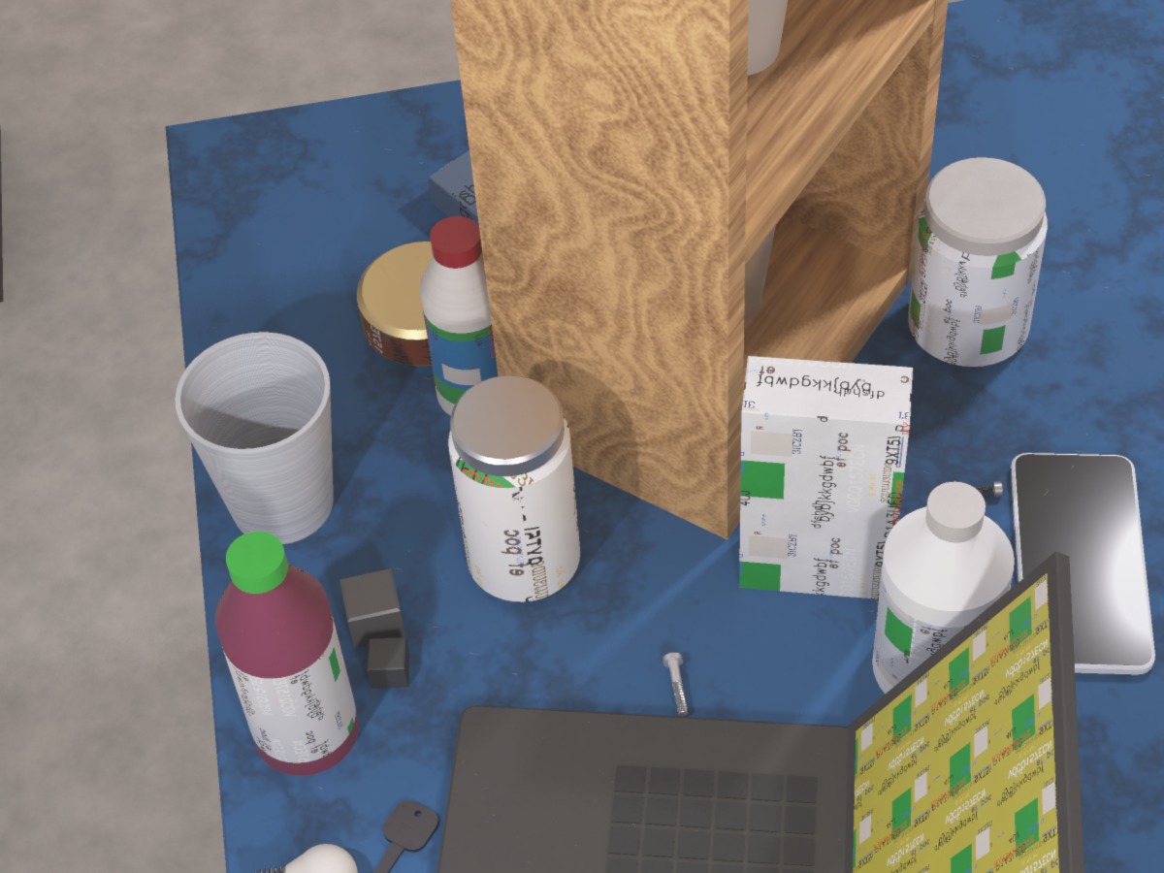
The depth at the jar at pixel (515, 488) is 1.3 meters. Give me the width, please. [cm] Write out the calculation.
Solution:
Depth ≈ 130.0 cm, as given
Edges: (456, 494), (573, 482)
Span in the image = √((573 − 456)² + (494 − 482)²) = 118 px
Focal length ≈ 2190 px
Physical span = depth × span in the image ÷ focal length = 130.0 × 118 ÷ 2190 = 7.0 cm
